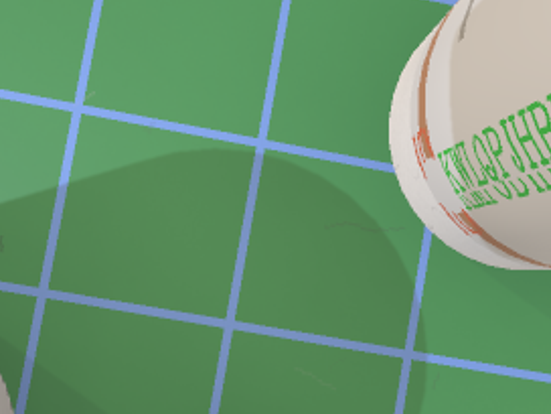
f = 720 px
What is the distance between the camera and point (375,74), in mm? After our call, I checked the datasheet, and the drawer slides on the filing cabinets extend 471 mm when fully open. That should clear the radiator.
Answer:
Approx. 137 millimetres.
